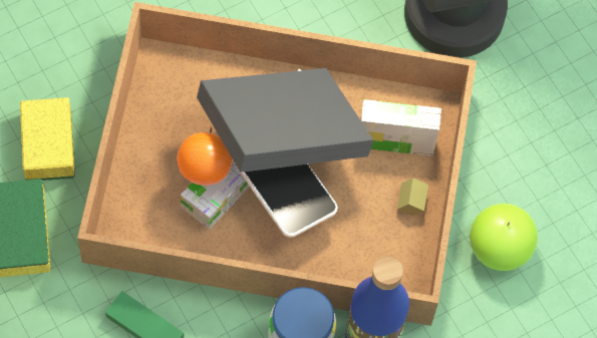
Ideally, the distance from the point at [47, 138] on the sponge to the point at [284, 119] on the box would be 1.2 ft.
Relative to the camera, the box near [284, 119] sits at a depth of 6.9 ft.
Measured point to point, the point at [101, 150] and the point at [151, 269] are 0.5 ft apart.
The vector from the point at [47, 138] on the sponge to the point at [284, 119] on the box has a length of 0.9 ft.
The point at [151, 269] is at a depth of 7 ft.
